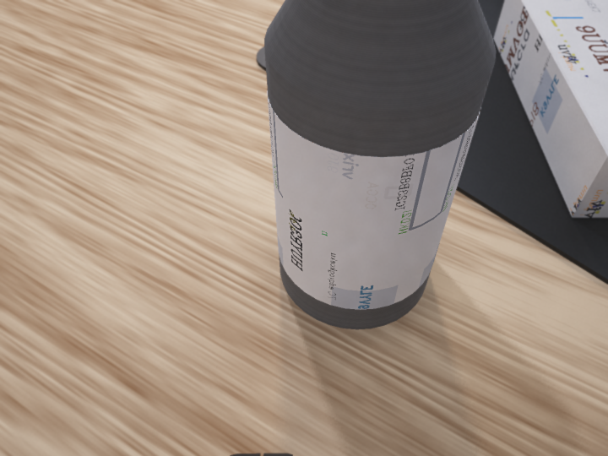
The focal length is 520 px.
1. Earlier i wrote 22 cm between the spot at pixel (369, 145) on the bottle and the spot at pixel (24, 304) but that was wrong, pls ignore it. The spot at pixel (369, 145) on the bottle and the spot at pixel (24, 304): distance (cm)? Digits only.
16.2
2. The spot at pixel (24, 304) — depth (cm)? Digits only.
21.2
